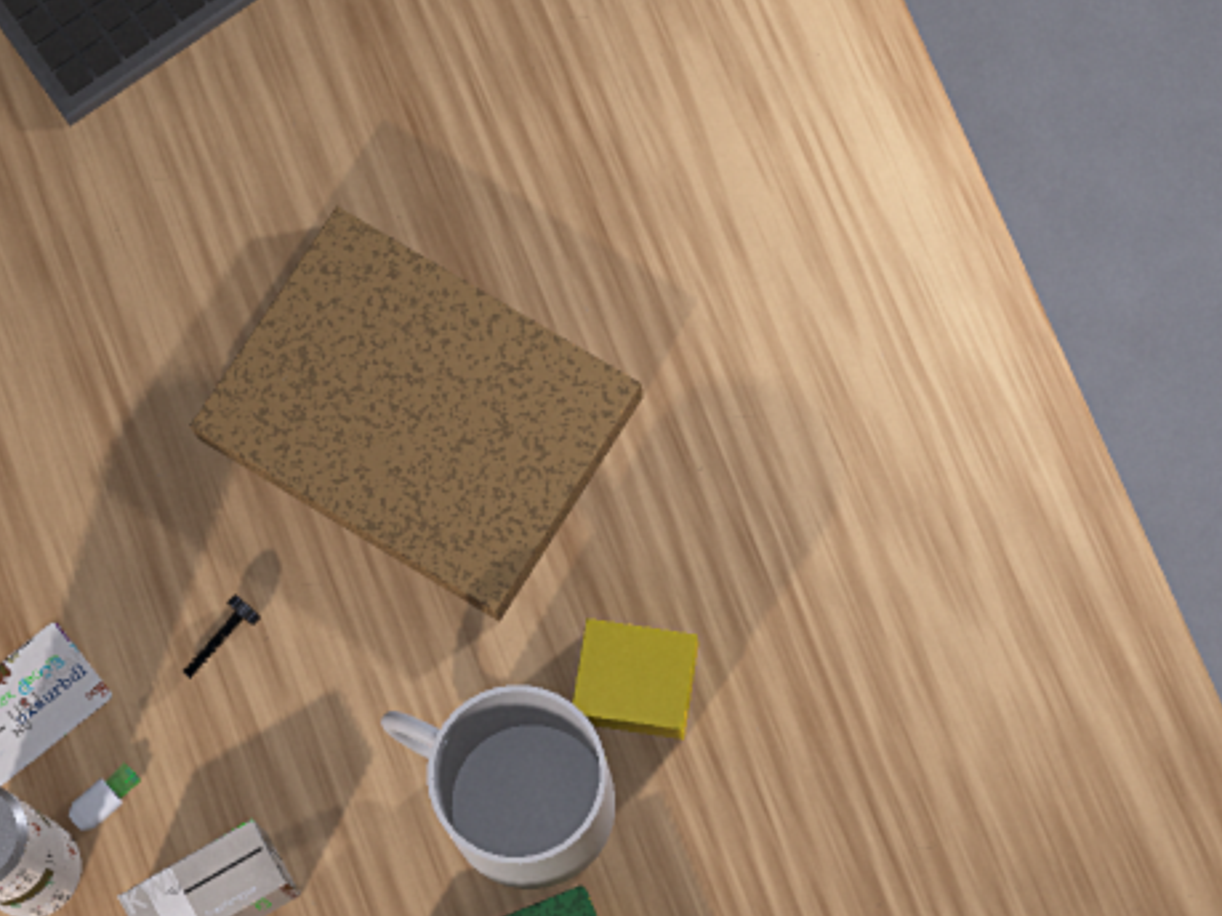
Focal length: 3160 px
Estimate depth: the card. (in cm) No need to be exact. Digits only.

170

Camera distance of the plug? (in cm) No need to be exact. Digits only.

167

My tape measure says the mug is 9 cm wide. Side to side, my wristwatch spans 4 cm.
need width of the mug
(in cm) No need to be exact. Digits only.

9

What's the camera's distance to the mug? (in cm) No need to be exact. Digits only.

165

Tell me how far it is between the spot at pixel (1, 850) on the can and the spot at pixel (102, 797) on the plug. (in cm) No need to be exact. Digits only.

13

